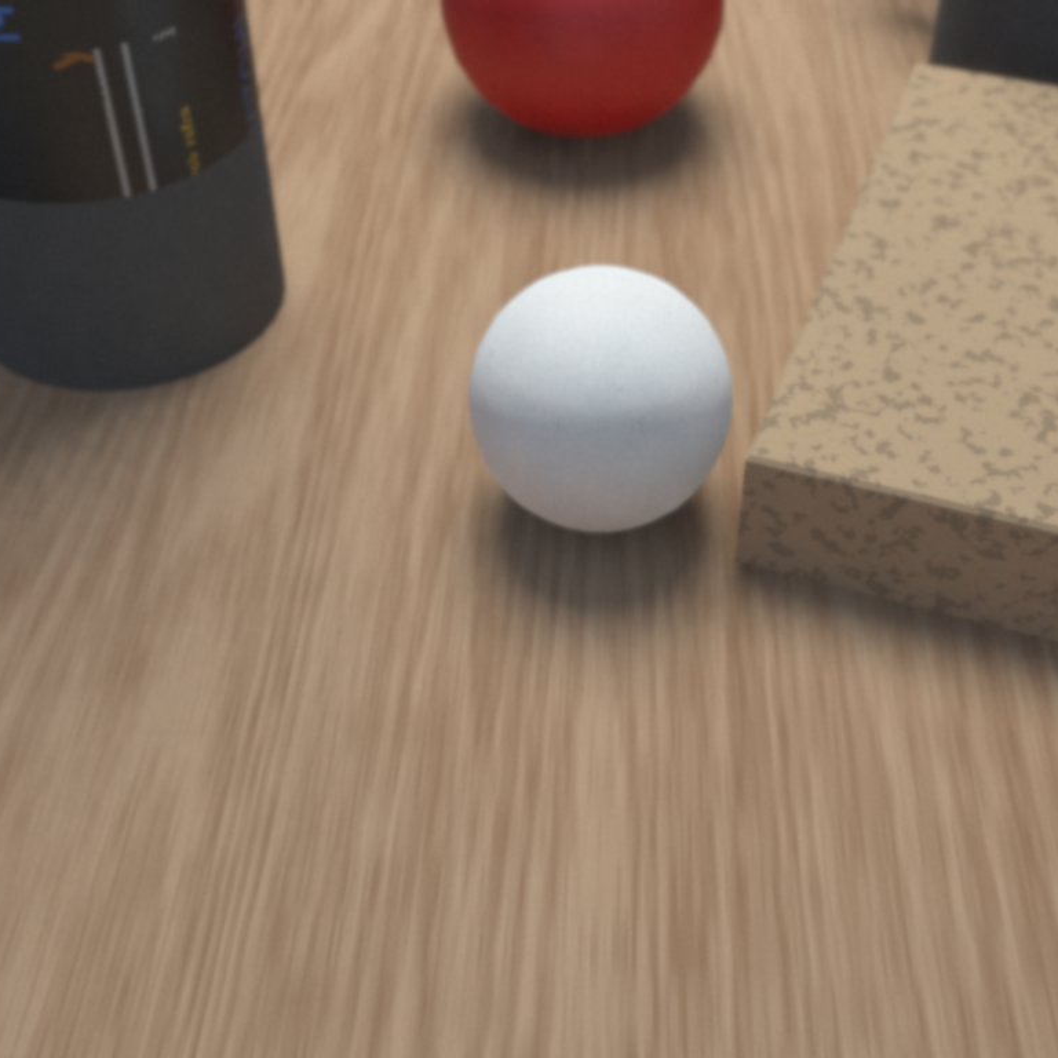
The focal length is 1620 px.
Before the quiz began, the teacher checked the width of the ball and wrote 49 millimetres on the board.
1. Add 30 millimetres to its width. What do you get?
79 millimetres.
